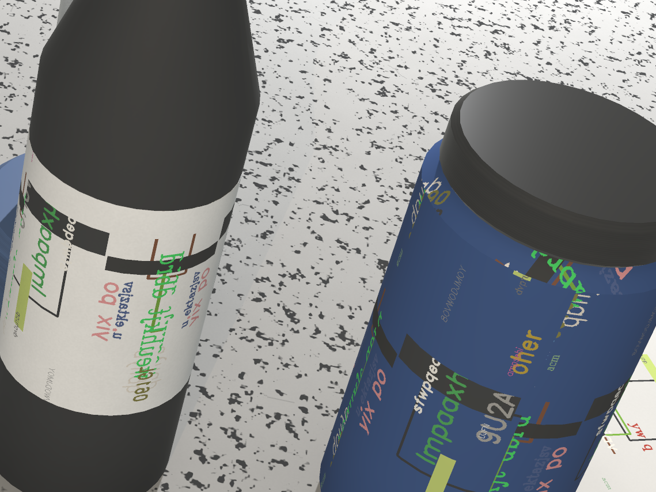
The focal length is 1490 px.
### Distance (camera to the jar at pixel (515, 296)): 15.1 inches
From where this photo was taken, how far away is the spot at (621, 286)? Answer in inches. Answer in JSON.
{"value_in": 15.1}

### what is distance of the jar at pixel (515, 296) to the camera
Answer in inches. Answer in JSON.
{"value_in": 15.1}

